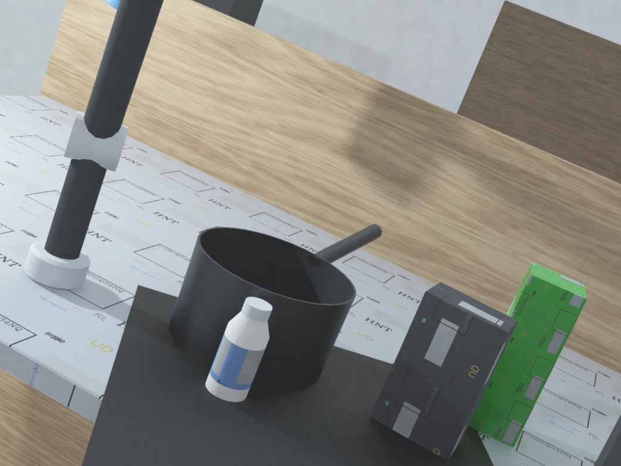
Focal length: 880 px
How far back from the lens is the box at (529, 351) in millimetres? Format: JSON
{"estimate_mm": 1061}

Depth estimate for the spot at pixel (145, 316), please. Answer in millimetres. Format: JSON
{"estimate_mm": 1060}

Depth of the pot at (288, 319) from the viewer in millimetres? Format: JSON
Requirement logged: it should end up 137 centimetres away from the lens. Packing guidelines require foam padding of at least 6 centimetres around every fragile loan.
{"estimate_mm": 966}

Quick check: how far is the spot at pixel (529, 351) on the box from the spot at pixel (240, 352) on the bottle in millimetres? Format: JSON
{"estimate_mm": 366}

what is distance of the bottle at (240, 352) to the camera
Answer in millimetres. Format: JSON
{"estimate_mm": 923}

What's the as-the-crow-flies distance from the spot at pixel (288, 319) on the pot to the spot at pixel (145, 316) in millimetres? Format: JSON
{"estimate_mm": 197}

